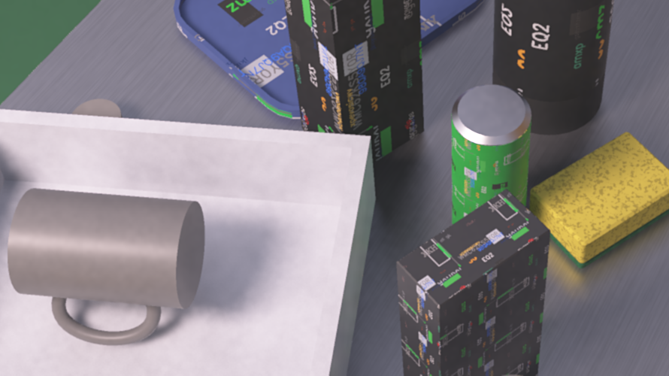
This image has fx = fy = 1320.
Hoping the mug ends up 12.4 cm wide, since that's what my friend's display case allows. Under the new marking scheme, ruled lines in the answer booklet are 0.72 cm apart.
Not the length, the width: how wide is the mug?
12.9 cm
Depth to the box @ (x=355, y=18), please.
89.8 cm
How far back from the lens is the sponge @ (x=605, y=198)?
95.2 cm
